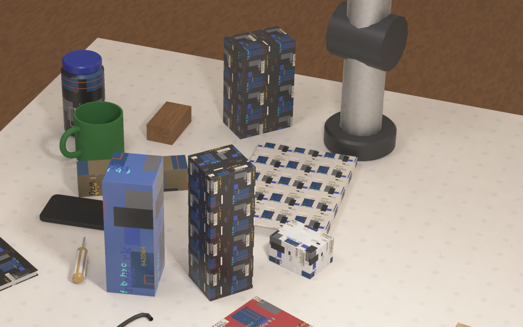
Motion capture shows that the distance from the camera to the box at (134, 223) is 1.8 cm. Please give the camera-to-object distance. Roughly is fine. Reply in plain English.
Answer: I think there's been a mix-up: it looks like 1.8m, not 1.8 cm.
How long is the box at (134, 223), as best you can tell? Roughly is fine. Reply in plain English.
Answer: close to 0.2m
